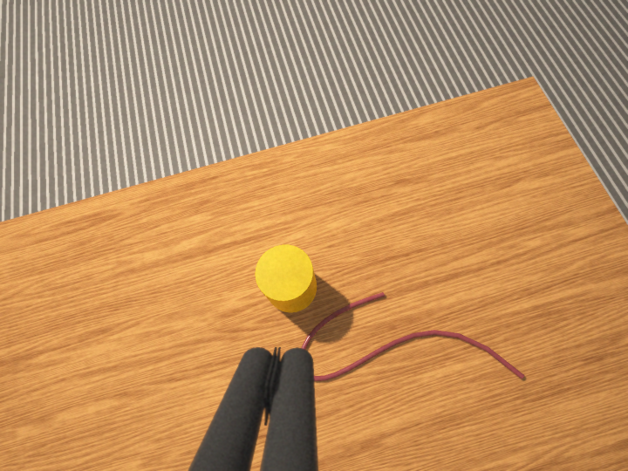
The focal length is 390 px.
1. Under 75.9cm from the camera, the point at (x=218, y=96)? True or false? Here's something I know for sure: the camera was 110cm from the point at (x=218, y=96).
false
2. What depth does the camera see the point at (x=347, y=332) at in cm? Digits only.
34.7
